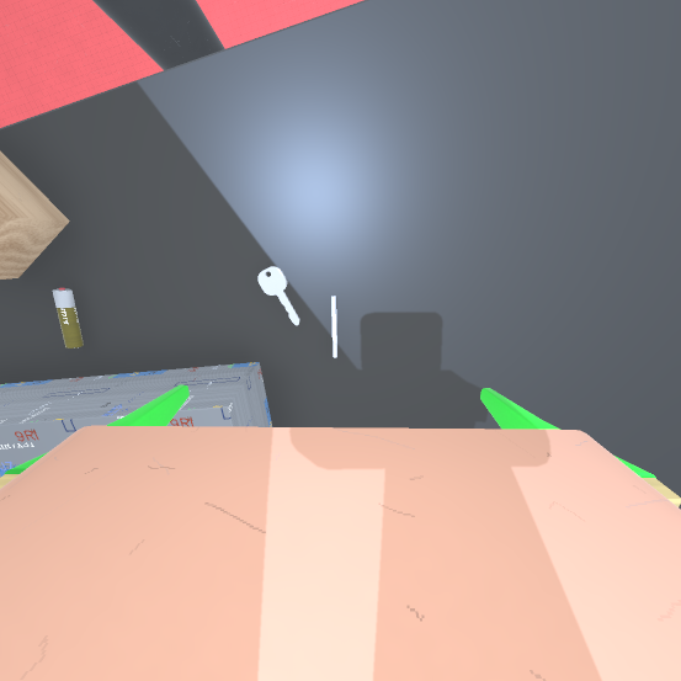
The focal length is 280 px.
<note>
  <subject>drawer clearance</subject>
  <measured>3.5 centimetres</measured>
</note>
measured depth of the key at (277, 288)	20.8 centimetres
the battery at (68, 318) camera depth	21 centimetres
